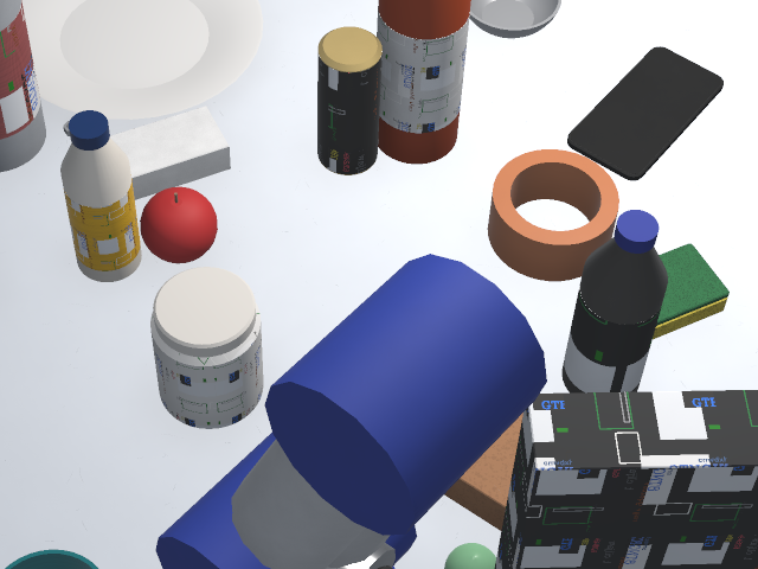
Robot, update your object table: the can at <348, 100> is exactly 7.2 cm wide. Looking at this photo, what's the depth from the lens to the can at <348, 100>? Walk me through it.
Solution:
True span = 7.2 cm (given)
Opposite edges: (318, 100), (379, 100)
Span in pixels = 379 − 318 = 61 px
Focal length ≈ 1610 px
Depth = focal length × true span ÷ span in pixels = 1610 × 7.2 ÷ 61 = 190.0 cm
